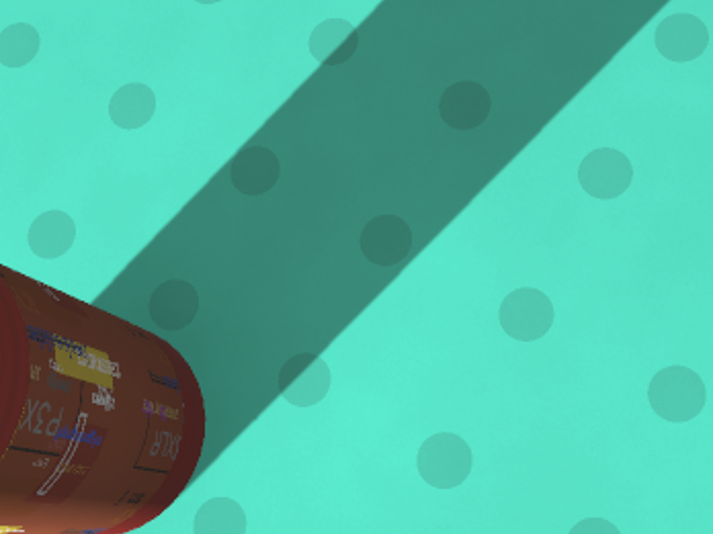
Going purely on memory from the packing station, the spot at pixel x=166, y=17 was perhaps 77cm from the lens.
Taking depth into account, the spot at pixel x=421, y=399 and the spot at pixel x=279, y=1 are 12cm apart.
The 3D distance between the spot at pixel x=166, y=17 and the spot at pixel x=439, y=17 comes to 8cm.
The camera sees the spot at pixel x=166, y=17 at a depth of 32cm.
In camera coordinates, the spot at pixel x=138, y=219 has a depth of 30cm.
